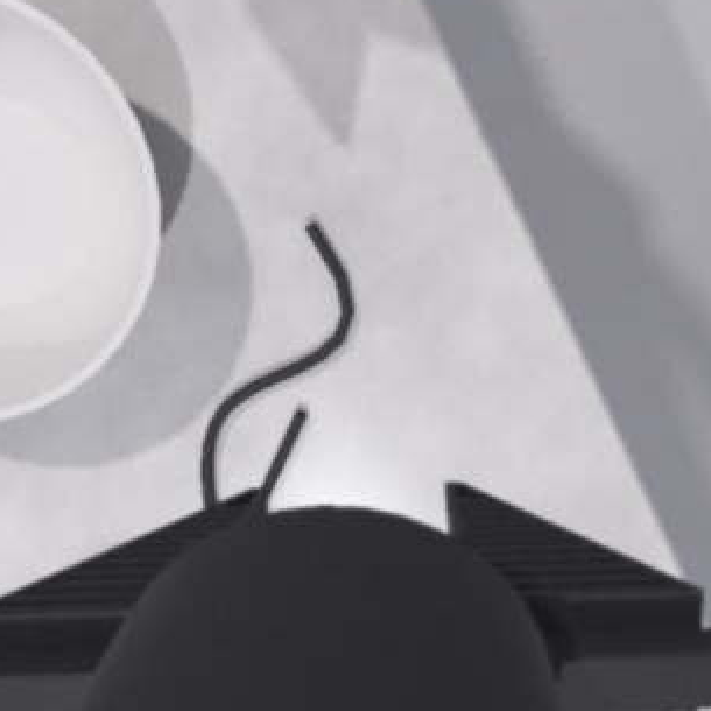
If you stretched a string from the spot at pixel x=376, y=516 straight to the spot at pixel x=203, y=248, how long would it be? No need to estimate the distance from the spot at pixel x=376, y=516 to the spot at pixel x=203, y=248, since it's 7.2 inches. 7.2 inches.
